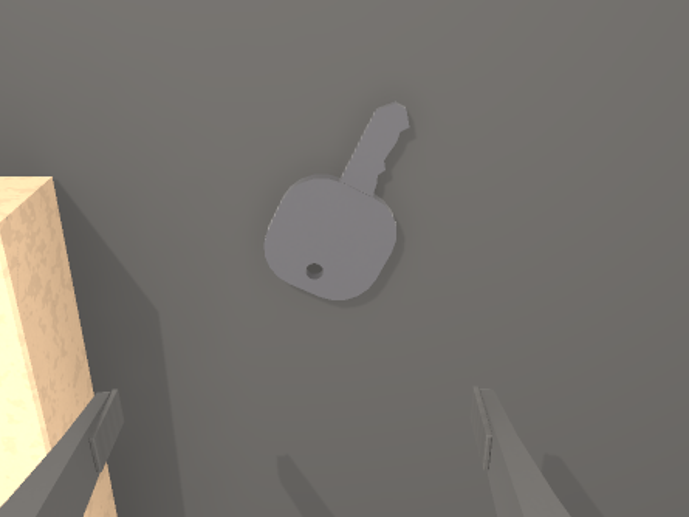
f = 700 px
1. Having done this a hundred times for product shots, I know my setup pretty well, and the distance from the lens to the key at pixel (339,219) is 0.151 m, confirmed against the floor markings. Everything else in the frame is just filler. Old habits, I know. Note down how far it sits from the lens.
0.151 m
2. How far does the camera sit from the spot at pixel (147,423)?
0.178 m
